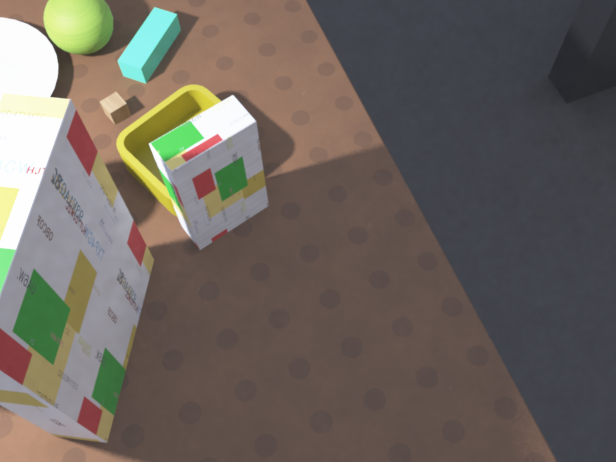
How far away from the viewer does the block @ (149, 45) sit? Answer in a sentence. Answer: It's about 88.9 centimetres away.
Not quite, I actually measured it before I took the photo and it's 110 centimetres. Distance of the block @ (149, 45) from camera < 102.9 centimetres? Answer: no
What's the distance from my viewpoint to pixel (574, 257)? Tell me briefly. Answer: Depth: 205.3 centimetres.
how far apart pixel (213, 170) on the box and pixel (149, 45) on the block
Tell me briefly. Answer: Straight line: 35.9 centimetres.
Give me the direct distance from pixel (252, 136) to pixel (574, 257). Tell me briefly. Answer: 149.5 centimetres
